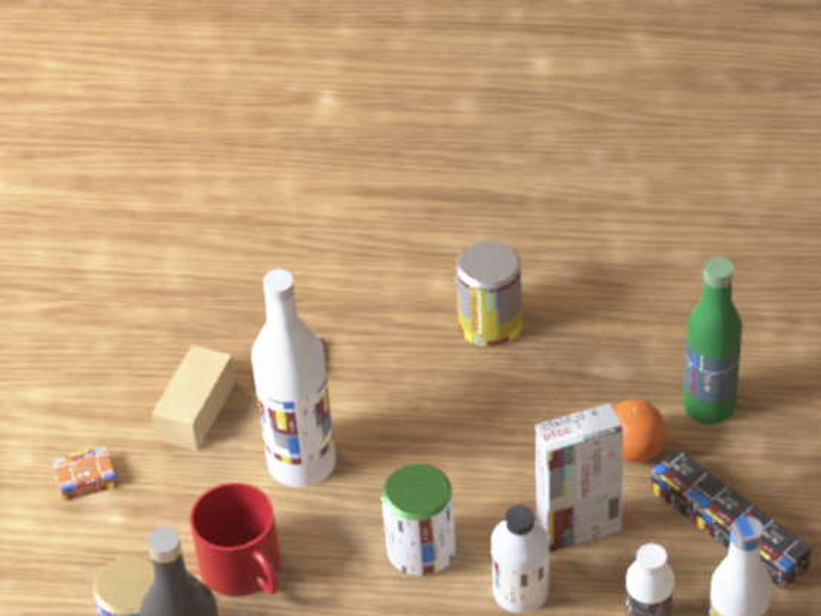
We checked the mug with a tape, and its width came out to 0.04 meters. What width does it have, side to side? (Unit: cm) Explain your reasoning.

True span = 4.0 cm (your figure)
There's nothing to calculate: the width is 4.0 cm.
